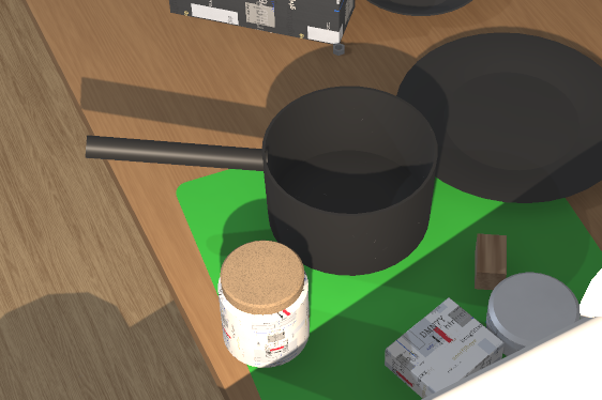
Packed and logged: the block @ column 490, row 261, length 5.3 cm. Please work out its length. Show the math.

Real size ≈ 5.3 cm (from the question)
There's nothing to calculate: the length is 5.3 cm.
